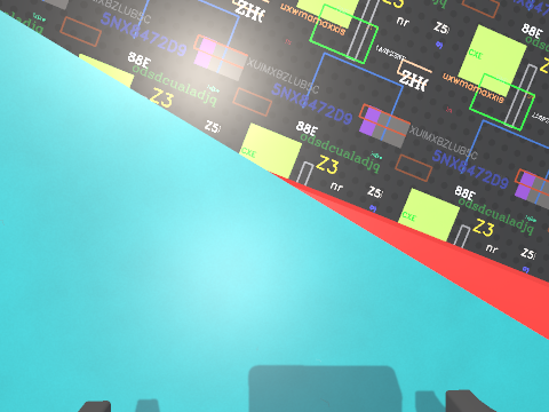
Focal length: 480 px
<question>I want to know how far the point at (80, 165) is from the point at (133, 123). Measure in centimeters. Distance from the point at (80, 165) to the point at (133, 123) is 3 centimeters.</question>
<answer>3 centimeters</answer>
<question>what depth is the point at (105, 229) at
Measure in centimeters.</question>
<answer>approx. 21 centimeters</answer>
